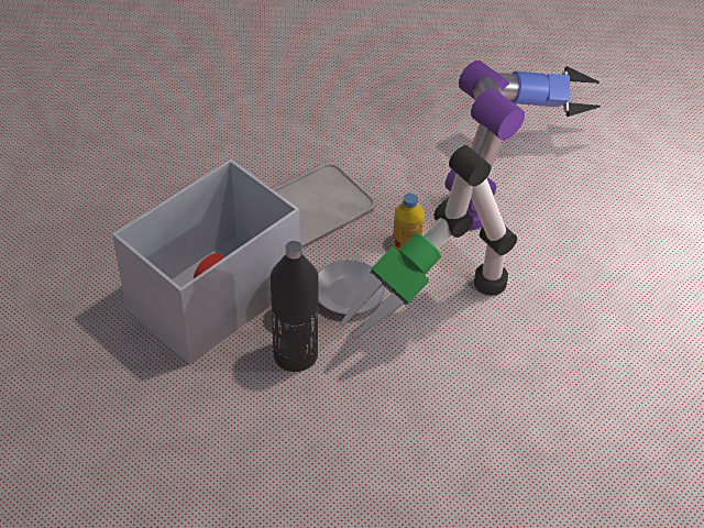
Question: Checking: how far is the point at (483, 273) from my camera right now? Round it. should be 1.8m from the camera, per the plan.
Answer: 2.4m

